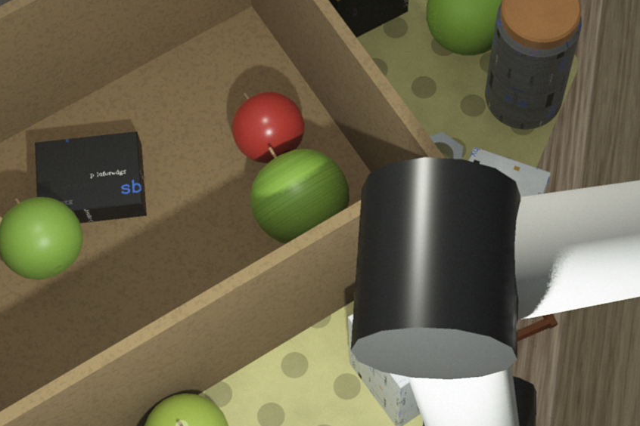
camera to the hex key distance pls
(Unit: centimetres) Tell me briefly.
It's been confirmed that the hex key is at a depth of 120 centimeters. 120 centimeters.
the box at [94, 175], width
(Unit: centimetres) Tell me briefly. 9 centimeters wide.
